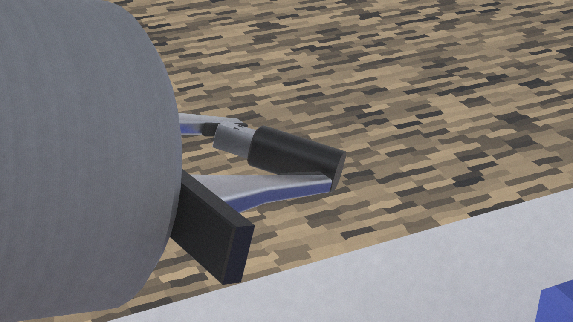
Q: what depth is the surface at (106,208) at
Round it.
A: ~20 cm.
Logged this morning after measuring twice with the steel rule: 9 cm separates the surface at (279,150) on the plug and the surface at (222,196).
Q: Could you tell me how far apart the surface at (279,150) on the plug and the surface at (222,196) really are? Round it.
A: 9 cm.
